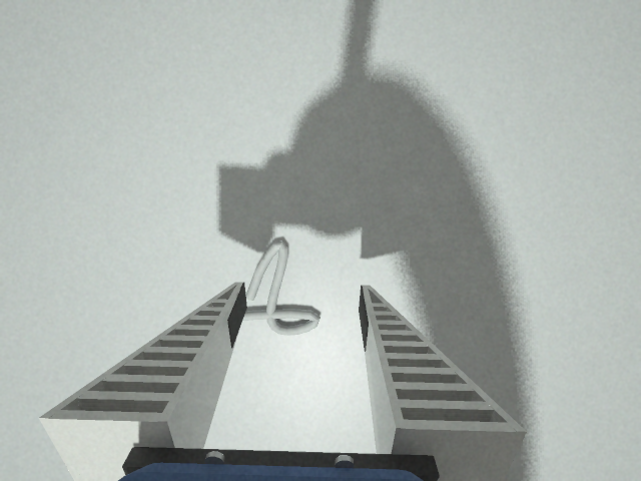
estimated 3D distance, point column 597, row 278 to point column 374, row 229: 14.1 centimeters.
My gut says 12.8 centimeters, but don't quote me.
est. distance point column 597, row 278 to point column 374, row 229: 14.1 centimeters.
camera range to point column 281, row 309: 20.8 centimeters.
